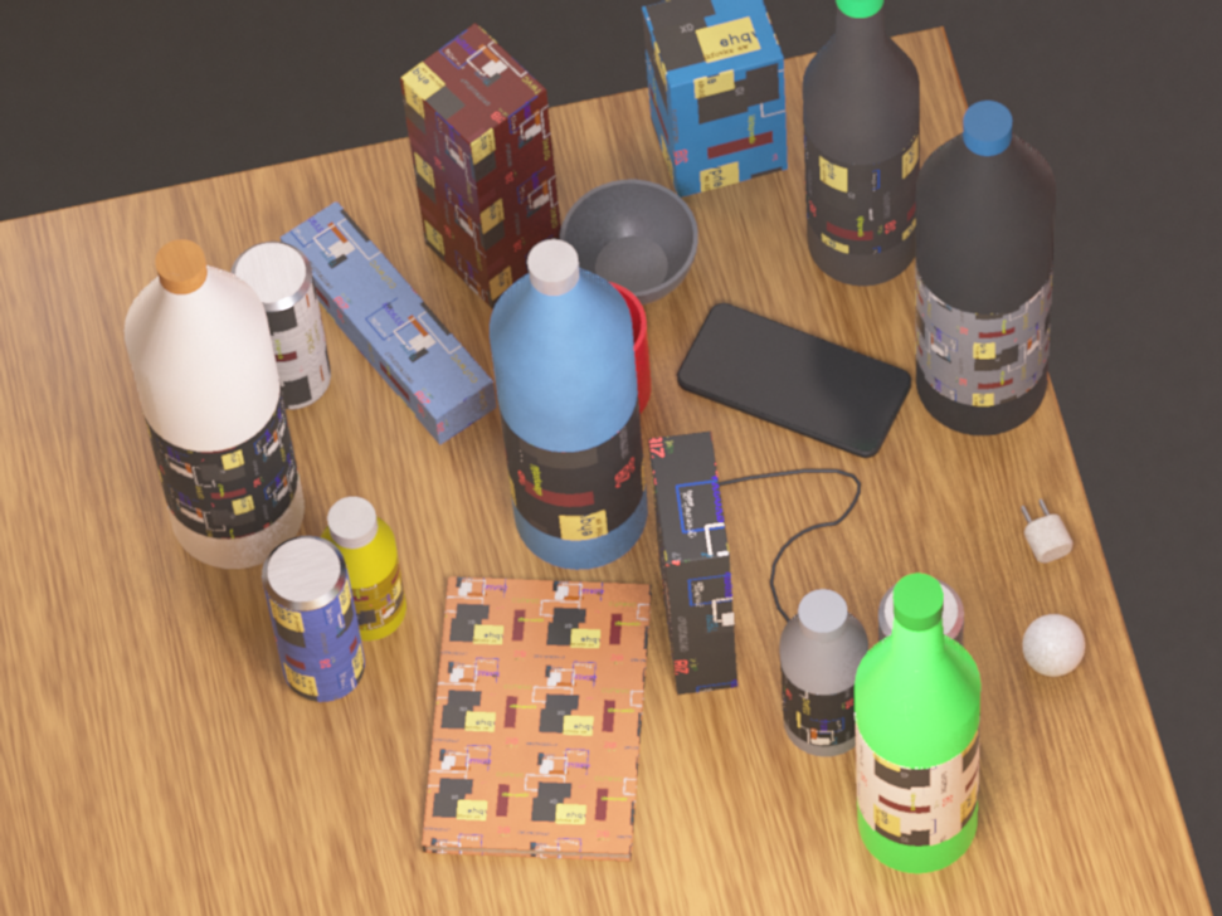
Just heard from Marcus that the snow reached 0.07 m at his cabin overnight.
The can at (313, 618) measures 0.05 m across.
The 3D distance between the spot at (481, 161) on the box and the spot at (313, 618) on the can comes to 0.32 m.
